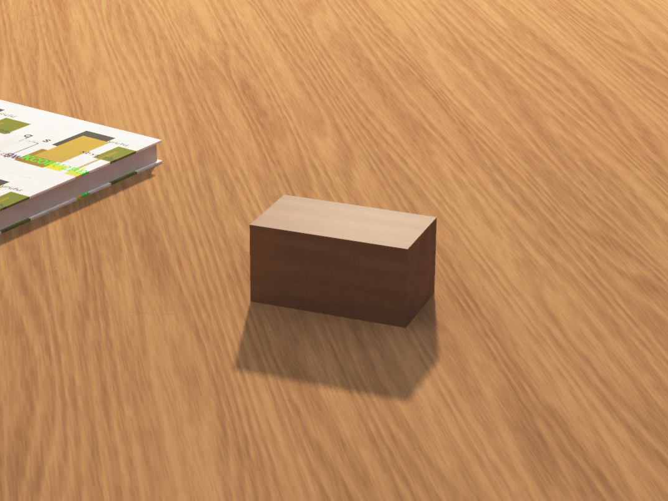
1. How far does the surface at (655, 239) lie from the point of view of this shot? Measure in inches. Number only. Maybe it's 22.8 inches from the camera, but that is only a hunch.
30.9
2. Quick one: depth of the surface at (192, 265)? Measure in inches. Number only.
29.7
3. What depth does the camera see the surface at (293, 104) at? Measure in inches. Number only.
37.4
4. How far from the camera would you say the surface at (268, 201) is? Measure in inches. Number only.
32.4
